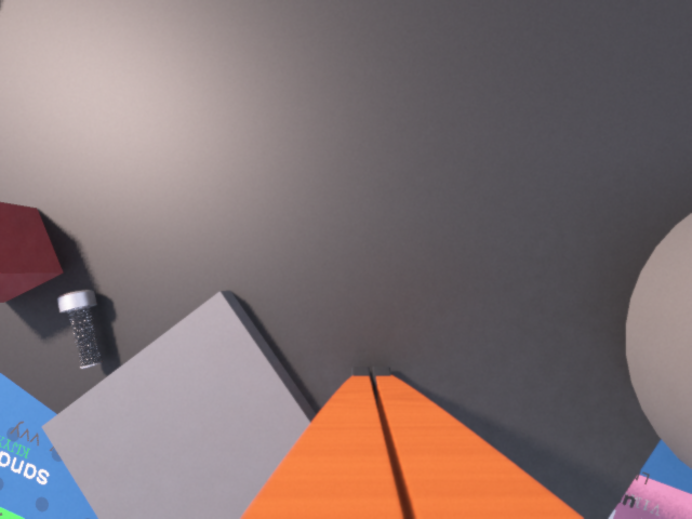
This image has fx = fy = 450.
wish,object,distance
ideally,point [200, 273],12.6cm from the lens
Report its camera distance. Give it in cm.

17.4cm.

